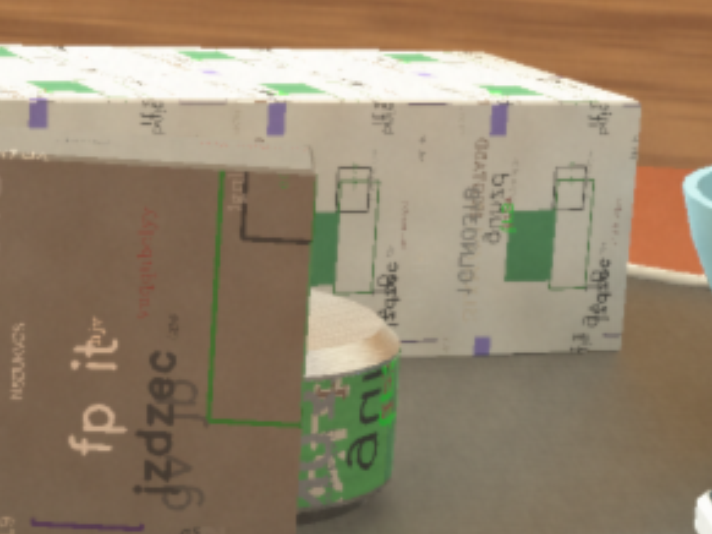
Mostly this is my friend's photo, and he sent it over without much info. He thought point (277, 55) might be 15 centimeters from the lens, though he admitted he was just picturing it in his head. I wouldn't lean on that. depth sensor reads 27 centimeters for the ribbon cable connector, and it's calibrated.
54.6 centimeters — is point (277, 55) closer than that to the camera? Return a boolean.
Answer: False
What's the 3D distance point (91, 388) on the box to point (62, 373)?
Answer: 0.5 centimeters.
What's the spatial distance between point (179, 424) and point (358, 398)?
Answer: 9.3 centimeters.
